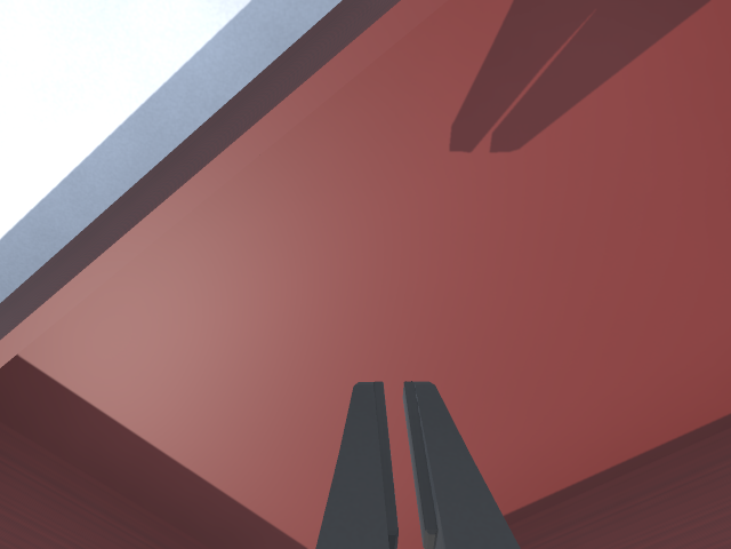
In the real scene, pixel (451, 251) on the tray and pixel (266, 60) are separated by 5.8 cm, point to point.
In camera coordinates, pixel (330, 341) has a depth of 15.3 cm.
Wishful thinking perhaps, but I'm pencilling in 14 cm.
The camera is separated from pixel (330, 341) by 15.3 cm.
